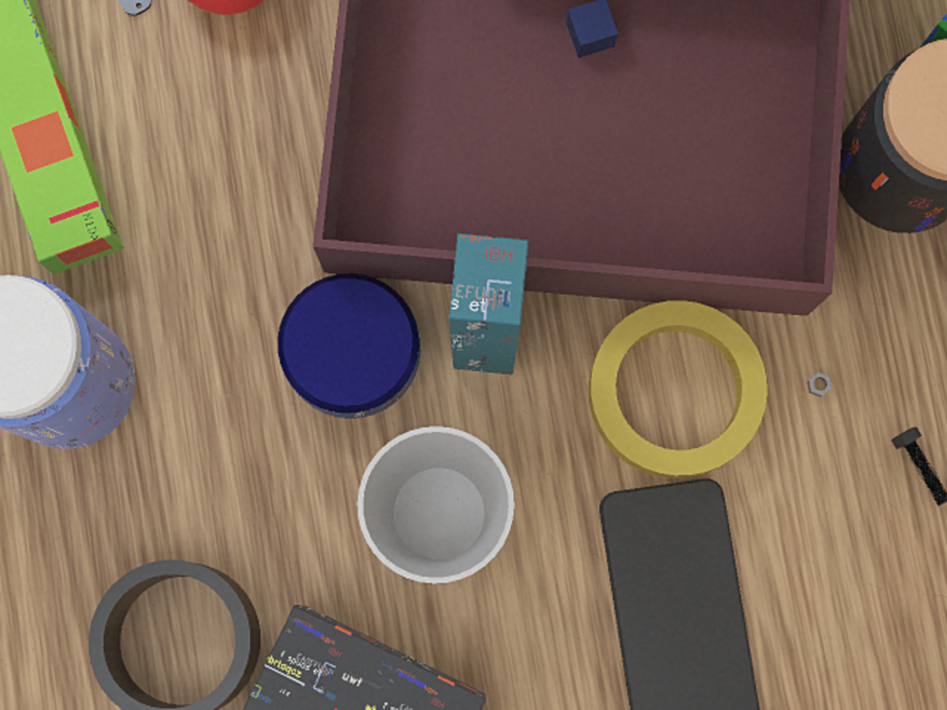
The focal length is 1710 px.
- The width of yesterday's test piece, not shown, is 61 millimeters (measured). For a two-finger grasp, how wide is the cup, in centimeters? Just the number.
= 8.6
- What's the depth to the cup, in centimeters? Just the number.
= 103.5
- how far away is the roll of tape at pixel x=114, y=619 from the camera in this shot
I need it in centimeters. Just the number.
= 100
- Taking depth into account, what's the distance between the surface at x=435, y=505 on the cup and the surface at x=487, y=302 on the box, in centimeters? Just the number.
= 20
